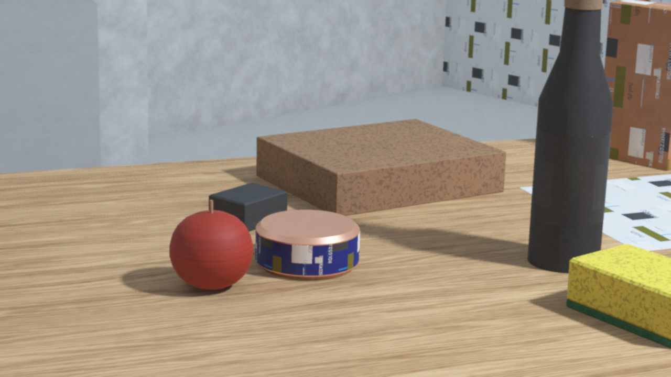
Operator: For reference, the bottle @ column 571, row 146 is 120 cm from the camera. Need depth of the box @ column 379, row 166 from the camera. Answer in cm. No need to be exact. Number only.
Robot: 140
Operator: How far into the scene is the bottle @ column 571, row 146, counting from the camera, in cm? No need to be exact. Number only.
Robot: 120
